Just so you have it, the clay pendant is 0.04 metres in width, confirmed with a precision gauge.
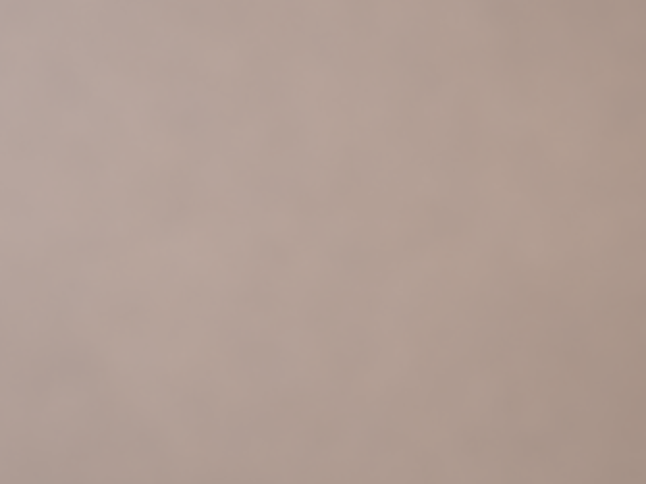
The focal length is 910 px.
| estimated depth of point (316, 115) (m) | 0.221 |
